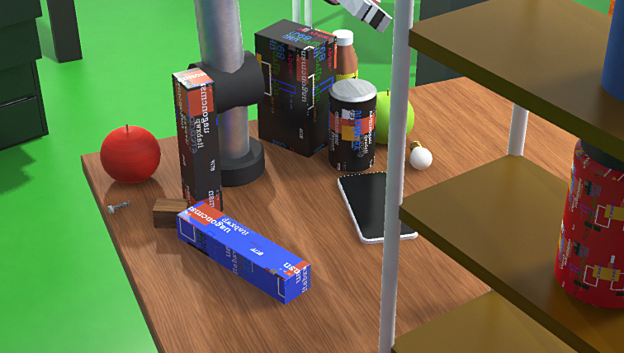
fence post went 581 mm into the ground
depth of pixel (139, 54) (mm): 3467
